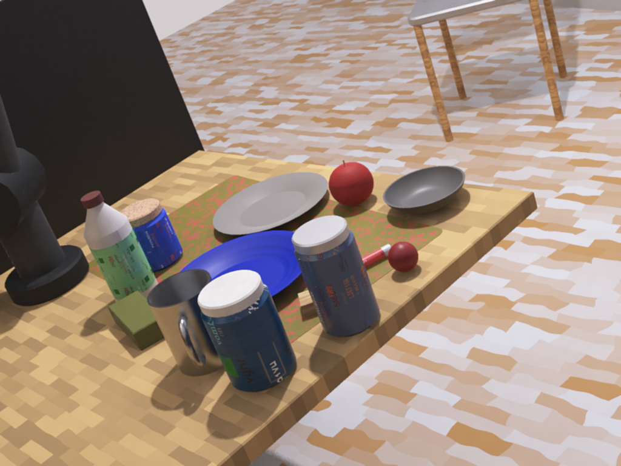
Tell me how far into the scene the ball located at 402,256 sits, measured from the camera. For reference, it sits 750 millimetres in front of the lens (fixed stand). 750 millimetres.
